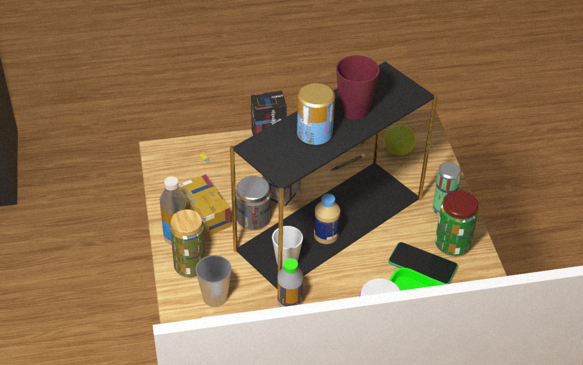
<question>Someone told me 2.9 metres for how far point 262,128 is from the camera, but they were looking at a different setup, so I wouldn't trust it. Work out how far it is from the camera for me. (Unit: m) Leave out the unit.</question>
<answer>2.51</answer>
